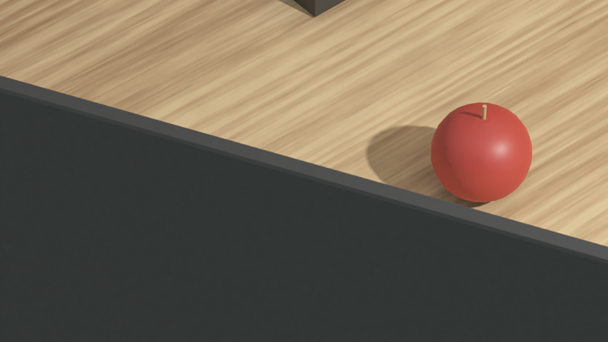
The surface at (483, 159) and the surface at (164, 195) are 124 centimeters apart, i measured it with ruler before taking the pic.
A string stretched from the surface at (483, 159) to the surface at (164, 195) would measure 124 centimeters.
